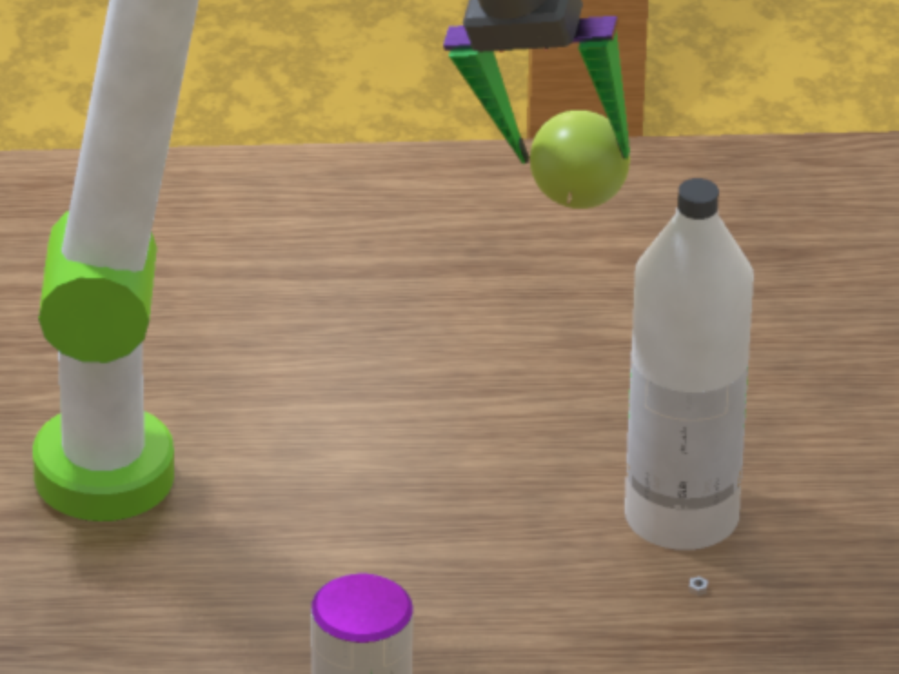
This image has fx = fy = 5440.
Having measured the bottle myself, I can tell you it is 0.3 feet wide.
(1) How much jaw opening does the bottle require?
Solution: 0.3 feet
